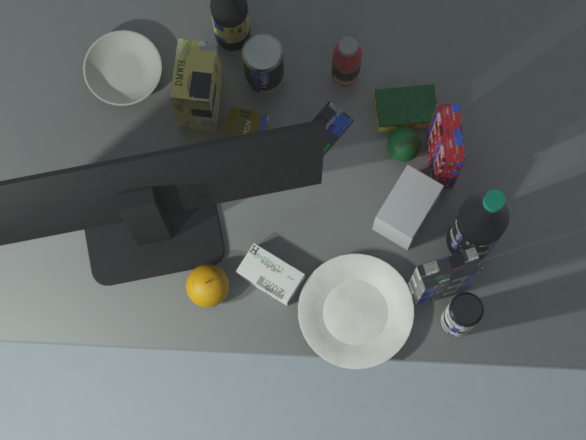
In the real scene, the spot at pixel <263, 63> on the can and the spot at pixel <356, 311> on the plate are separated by 0.43 m, point to point.
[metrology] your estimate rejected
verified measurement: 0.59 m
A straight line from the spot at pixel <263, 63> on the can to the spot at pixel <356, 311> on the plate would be 0.59 m long.
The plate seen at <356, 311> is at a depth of 3.13 m.
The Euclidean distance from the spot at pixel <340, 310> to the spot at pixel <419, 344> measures 0.19 m.
